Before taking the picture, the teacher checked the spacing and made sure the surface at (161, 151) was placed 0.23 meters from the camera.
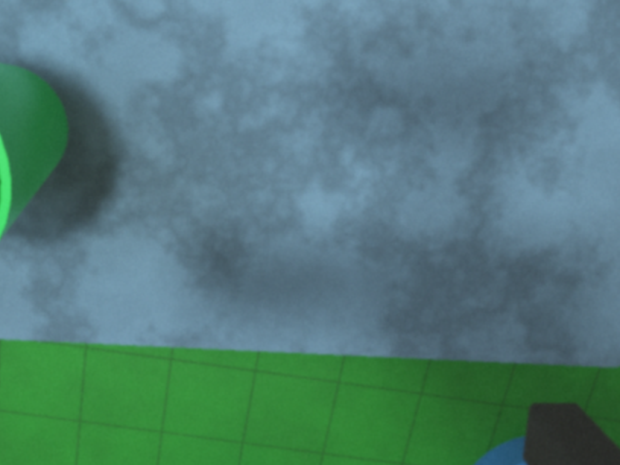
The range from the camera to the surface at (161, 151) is 0.23 meters.
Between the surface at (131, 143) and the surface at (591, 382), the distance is 0.2 meters.
